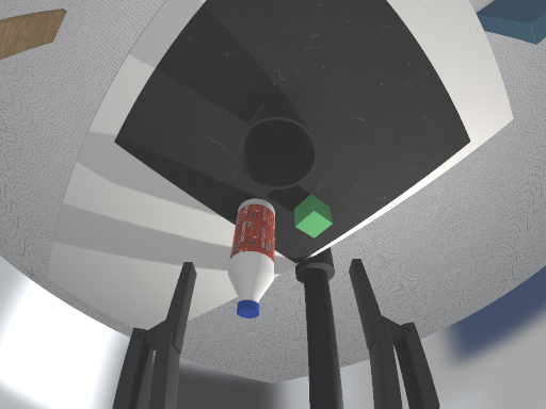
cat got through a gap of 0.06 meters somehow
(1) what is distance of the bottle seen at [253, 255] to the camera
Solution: Around 0.36 meters.
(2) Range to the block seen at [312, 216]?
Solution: The camera is 0.42 meters from the block seen at [312, 216].
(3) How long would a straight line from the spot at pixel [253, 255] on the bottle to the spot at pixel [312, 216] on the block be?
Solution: roughly 0.12 meters
